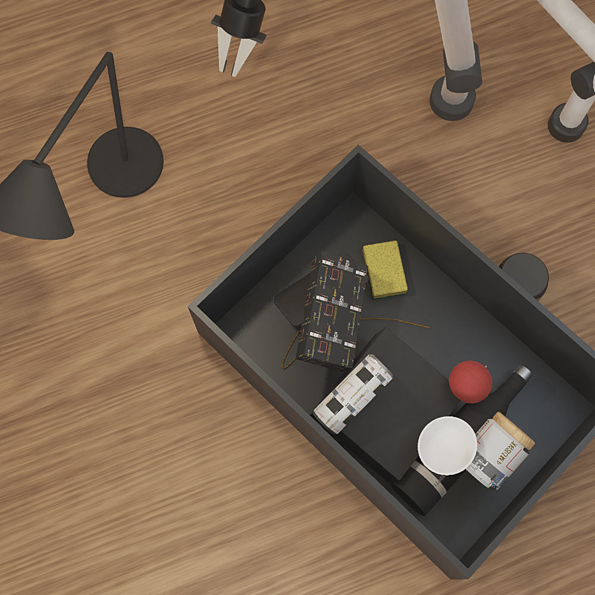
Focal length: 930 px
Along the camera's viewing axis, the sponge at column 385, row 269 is 1.67 meters out.
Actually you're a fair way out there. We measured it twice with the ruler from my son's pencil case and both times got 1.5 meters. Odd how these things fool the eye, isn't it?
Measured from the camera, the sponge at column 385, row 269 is 1.5 meters away.
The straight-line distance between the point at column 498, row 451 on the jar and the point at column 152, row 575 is 0.54 meters.
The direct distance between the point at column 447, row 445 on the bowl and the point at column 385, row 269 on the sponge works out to 0.31 meters.
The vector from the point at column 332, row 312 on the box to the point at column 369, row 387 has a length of 0.13 meters.
